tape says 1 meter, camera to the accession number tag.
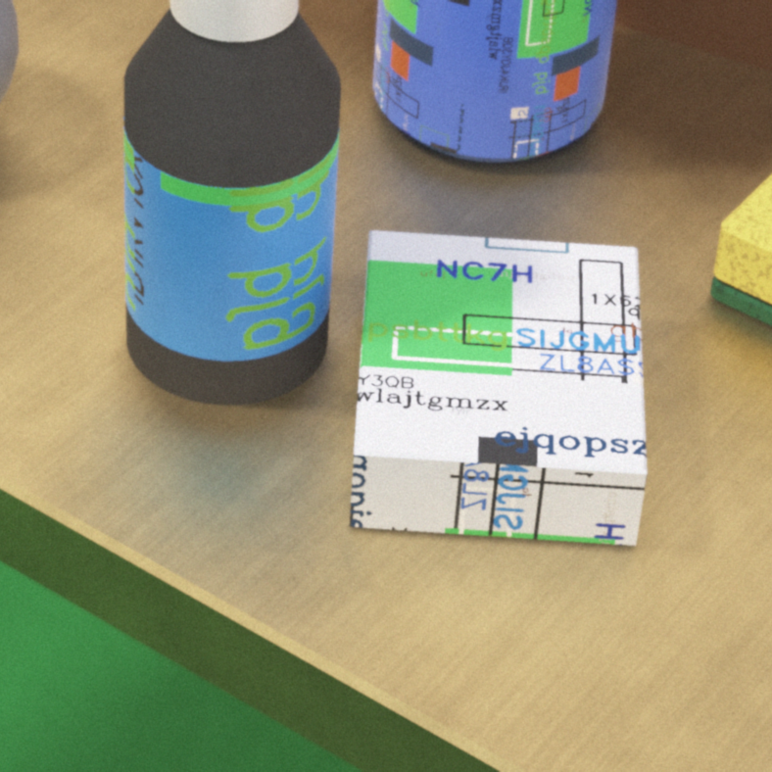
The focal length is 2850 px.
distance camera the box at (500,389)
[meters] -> 0.688 meters
